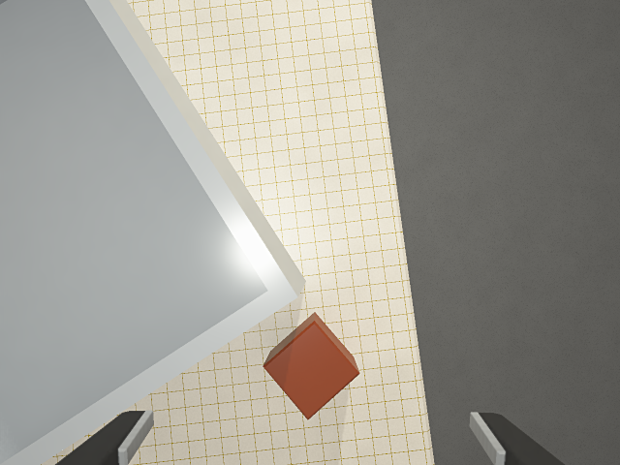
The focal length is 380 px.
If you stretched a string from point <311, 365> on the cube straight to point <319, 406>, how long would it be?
1.8 centimetres

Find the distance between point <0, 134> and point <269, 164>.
15.1 centimetres

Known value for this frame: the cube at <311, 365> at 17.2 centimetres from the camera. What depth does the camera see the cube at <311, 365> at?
17.2 centimetres

